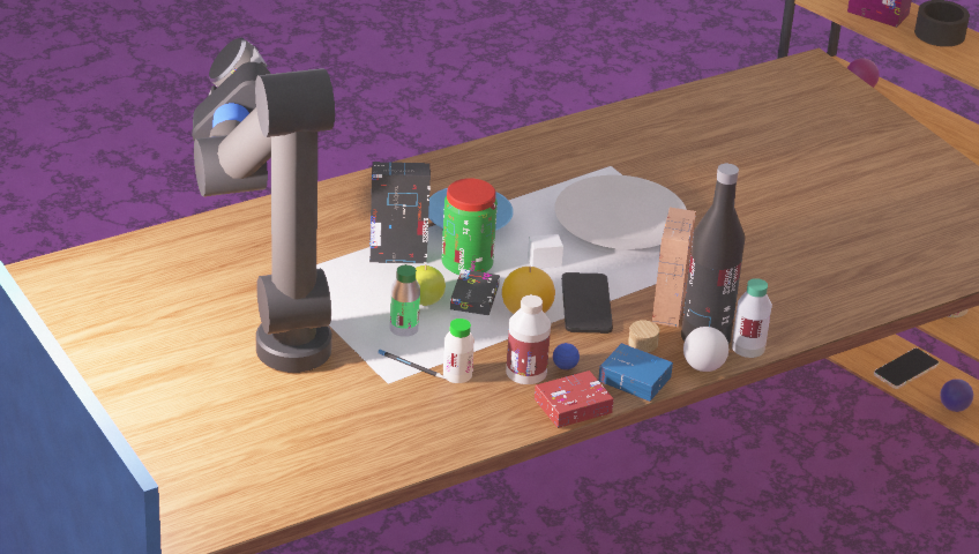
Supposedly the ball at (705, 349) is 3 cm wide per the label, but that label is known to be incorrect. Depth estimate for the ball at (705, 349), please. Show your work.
Physical span: about 6.4 cm
Edges: (684, 349), (727, 349)
Span in the image = 727 - 684 = 43 px
Focal length: about 2280 px
Depth = focal length * physical span / span in the image = 2280 * 6.4 / 43 = 339.3 cm
